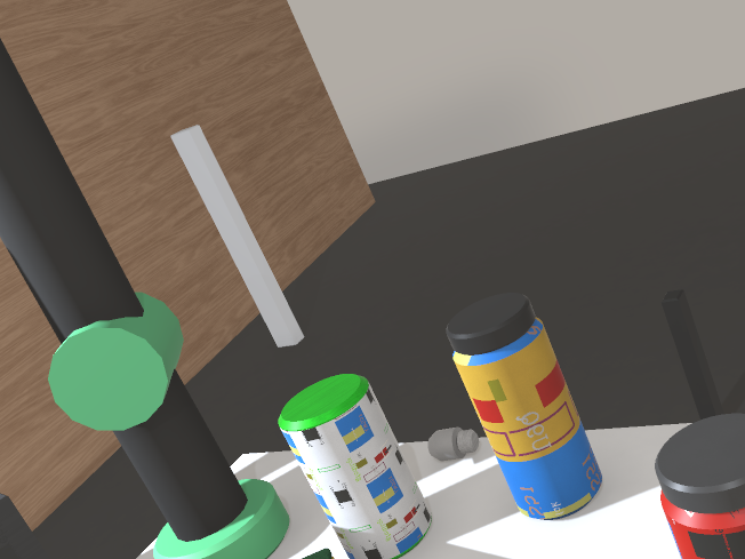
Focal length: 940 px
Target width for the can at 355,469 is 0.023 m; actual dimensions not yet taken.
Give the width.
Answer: 0.064 m
